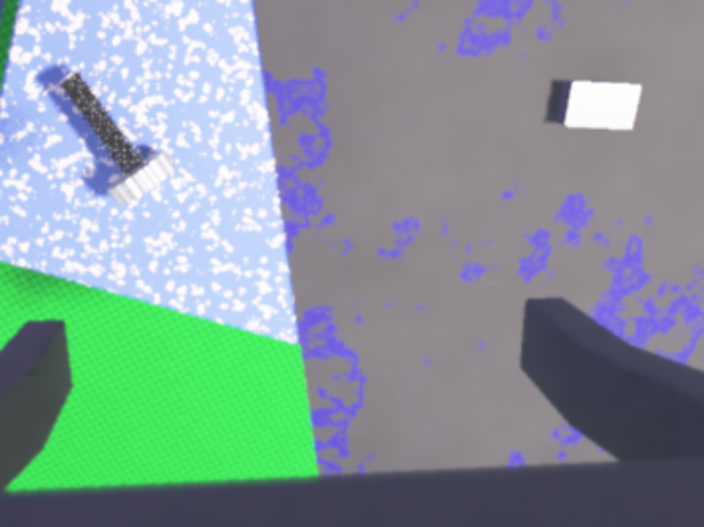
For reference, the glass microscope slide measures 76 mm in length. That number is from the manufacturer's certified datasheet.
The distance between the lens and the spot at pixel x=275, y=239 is 426 mm.
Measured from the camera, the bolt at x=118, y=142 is 367 mm away.
